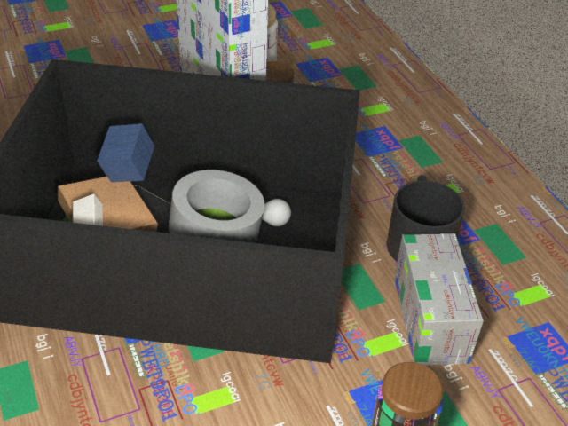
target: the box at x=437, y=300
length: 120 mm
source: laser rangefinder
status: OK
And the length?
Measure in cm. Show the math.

Actual size = 12.0 cm (as stated)
Answer: 12.0 cm
